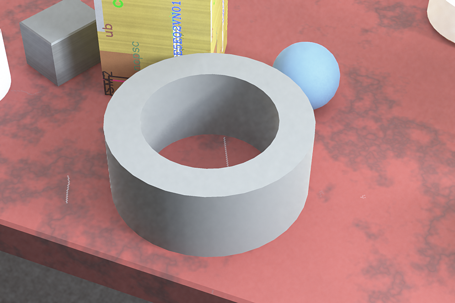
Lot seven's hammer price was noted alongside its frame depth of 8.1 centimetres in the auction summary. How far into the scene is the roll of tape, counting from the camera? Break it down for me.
Physical size ≈ 11.0 cm
Edge pixels: (105, 146), (311, 163)
Size in the image = √((311 - 105)² + (163 - 146)²) = 207 px
Focal length ≈ 870 px
Depth = focal length · physical size / size in the image = 870 · 11.0 / 207 = 46.2 cm
